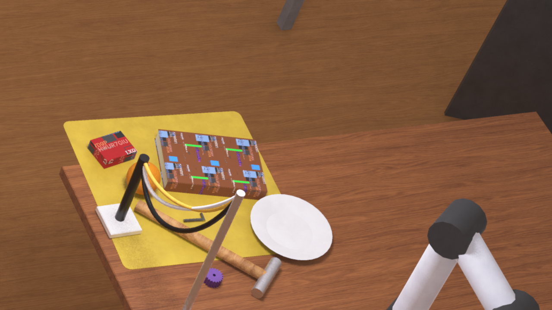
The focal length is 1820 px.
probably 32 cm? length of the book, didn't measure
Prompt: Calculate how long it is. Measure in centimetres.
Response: 24

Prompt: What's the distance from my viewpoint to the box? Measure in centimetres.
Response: 399

